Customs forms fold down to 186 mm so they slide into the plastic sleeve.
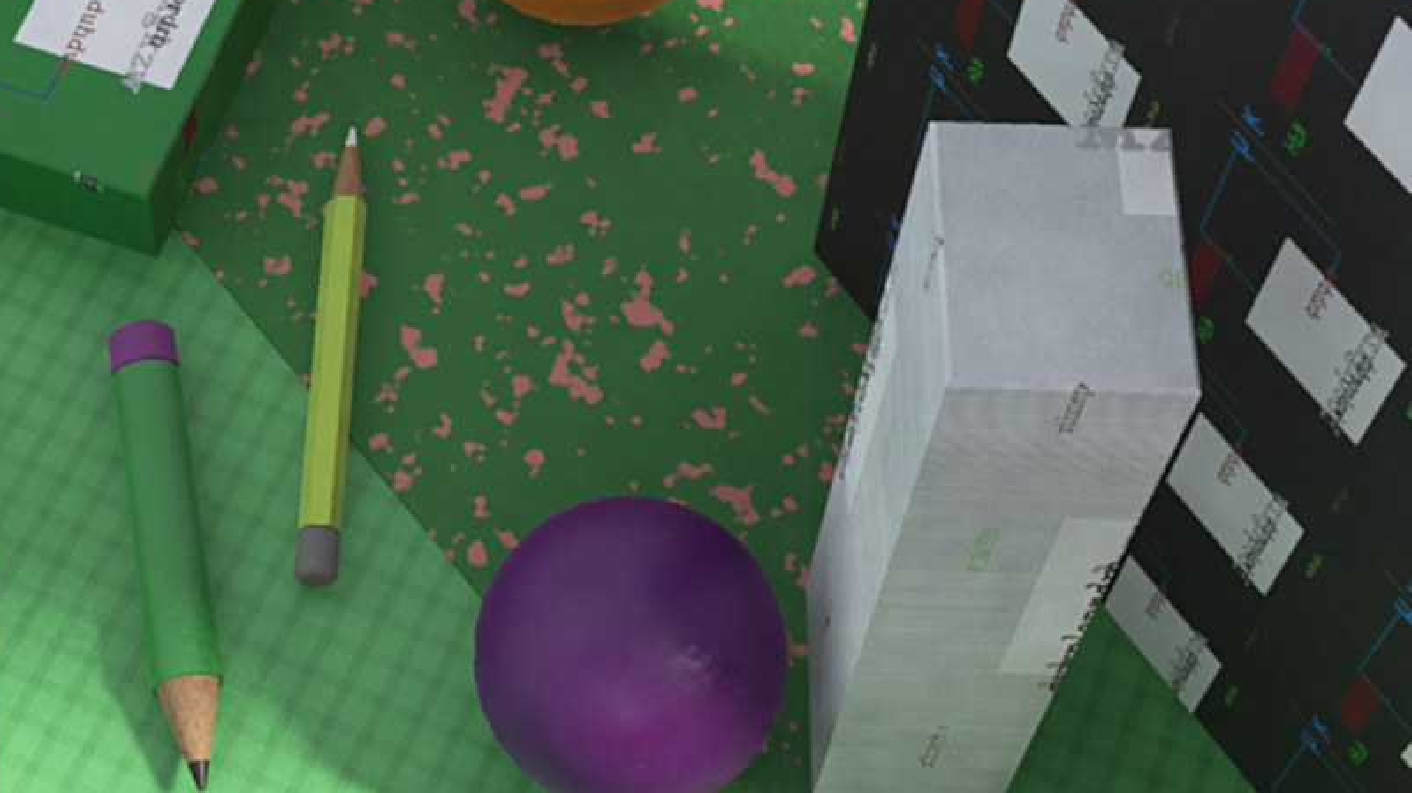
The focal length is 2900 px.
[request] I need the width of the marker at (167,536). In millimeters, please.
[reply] 15 mm
